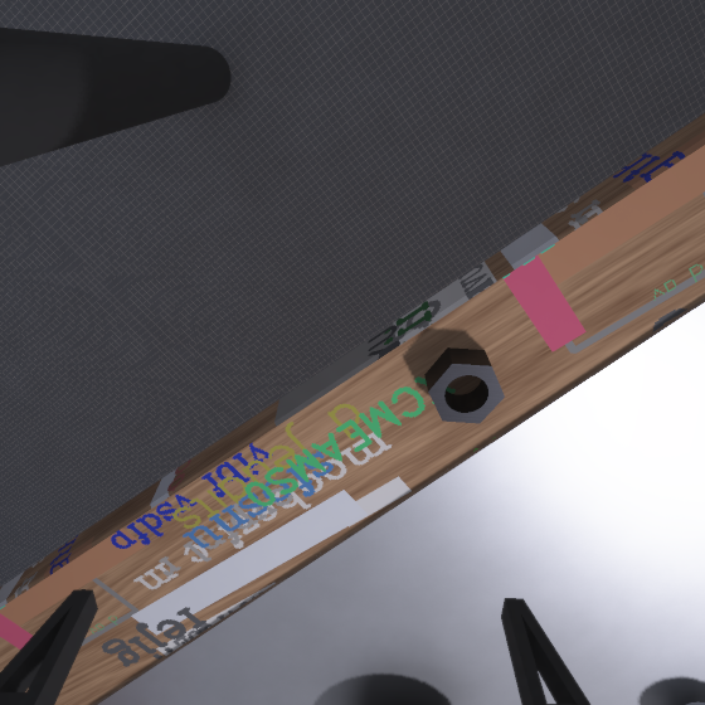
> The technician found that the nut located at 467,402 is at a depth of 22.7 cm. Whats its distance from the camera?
22.7 cm
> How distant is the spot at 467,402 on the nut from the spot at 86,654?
~24.5 cm
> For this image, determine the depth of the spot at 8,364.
~98.8 cm
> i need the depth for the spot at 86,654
~30.6 cm
